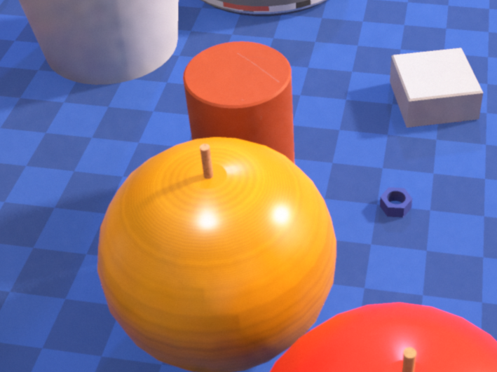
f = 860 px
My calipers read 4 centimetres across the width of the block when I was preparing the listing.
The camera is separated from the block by 40 centimetres.
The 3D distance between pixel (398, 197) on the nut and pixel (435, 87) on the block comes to 6 centimetres.
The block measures 4 centimetres across.
